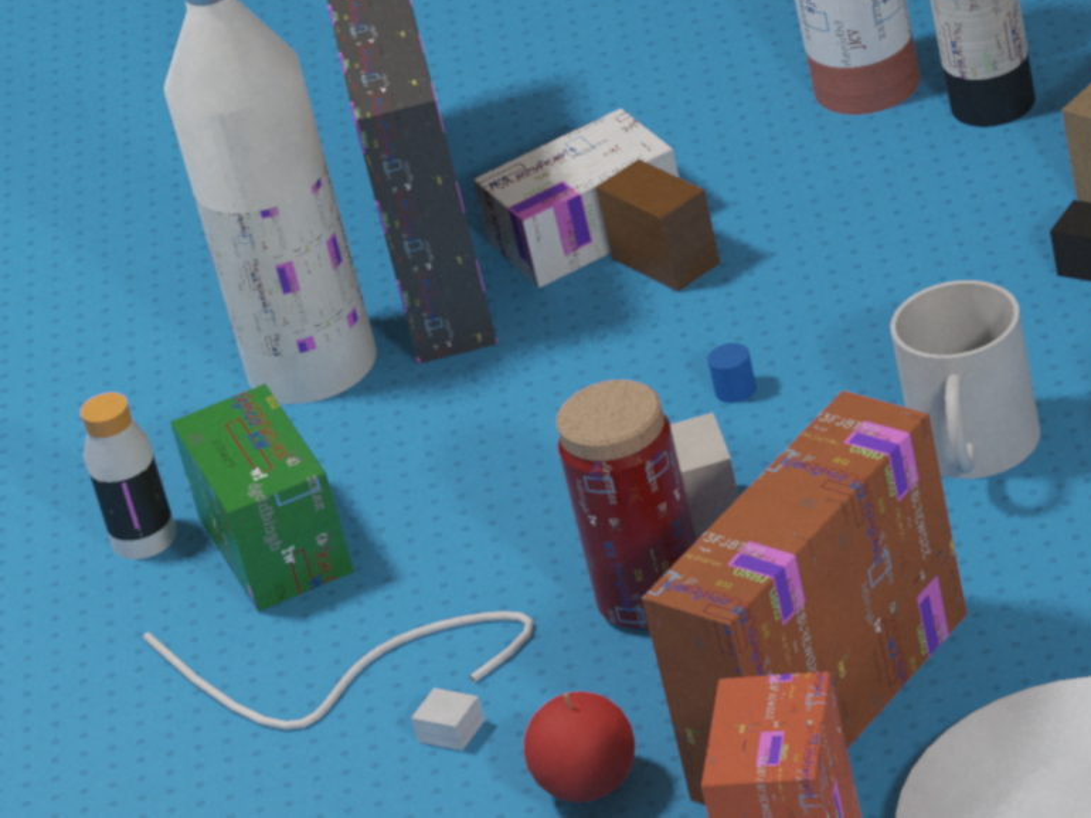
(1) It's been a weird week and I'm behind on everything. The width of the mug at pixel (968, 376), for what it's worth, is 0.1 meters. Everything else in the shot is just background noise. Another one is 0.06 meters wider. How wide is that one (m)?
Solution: 0.16
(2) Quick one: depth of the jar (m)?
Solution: 3.59
